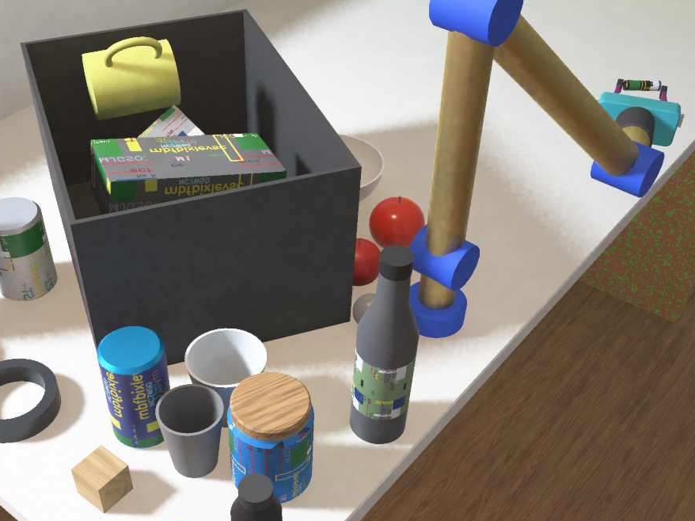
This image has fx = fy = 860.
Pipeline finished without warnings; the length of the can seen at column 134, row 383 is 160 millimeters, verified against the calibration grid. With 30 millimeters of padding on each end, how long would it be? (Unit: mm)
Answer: 220
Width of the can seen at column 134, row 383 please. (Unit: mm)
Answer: 78
